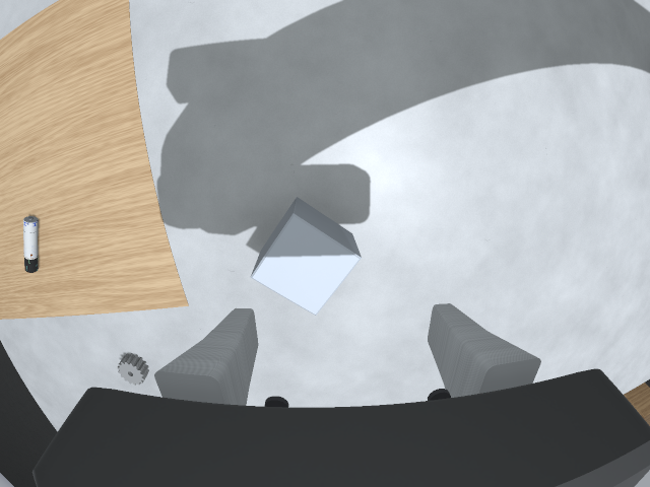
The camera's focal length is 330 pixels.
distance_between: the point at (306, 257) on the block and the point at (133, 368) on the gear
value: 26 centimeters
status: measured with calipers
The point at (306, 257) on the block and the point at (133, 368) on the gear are 26 centimeters apart.
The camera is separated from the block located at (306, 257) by 24 centimeters.
